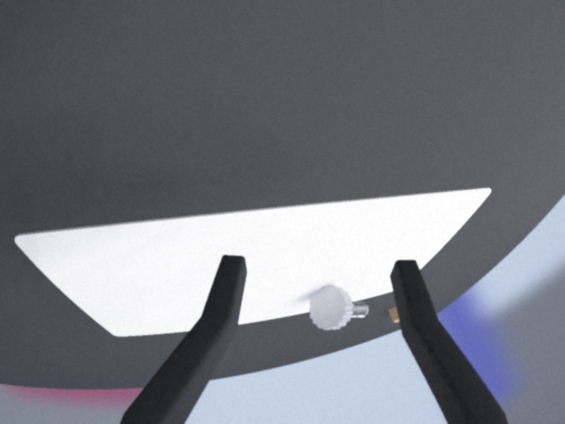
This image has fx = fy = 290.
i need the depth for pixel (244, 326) about 36.5 cm
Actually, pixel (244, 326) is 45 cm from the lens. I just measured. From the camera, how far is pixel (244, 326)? 45 cm
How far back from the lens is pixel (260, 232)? about 24.1 cm
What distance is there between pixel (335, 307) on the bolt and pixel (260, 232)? about 17.5 cm
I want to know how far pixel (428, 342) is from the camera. about 9.9 cm
